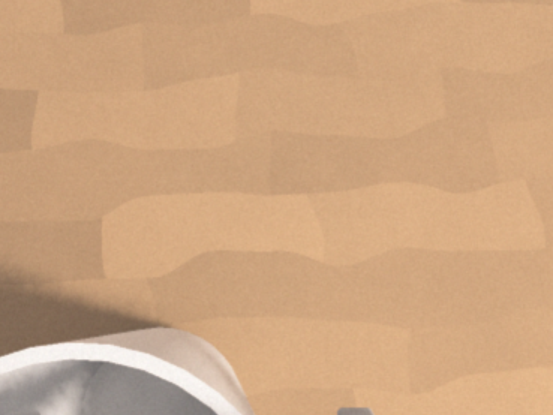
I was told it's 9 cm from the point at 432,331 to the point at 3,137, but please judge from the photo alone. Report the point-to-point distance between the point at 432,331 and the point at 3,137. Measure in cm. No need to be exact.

18

